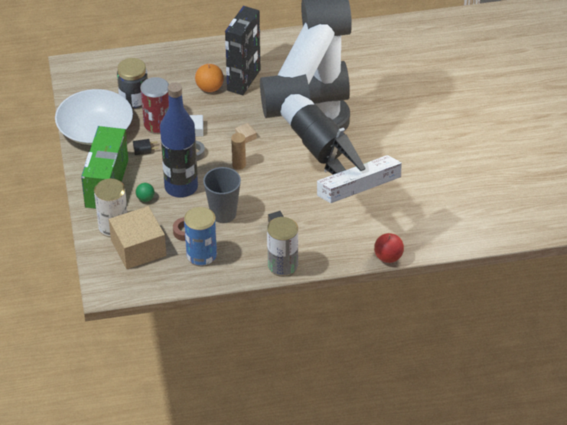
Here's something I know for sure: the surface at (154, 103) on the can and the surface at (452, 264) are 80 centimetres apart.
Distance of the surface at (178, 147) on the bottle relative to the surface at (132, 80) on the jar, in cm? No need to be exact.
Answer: 33 centimetres
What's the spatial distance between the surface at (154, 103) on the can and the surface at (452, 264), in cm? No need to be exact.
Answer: 80 centimetres
